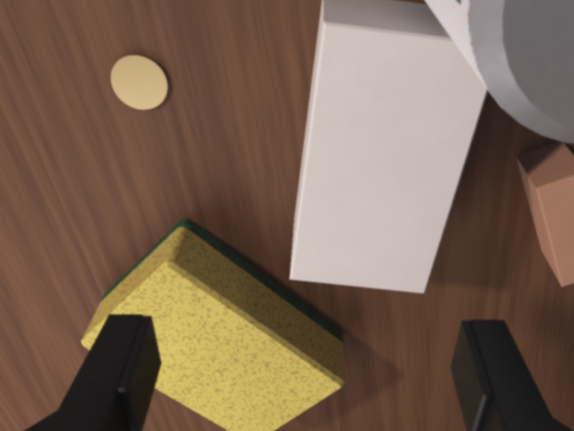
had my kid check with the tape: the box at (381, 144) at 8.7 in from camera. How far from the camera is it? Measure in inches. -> 8.7 in
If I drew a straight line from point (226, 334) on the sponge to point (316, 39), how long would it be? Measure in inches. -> 6.3 in
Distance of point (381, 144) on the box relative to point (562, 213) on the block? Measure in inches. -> 4.2 in
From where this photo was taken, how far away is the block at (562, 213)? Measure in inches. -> 10.2 in
